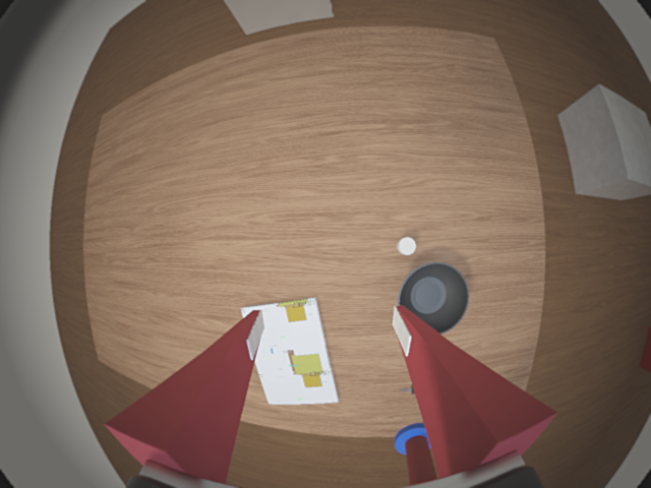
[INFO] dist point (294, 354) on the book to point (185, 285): 11 inches
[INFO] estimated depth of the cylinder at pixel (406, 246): 15 inches
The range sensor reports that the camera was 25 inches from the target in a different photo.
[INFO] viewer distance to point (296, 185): 17 inches
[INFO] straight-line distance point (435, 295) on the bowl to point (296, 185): 12 inches
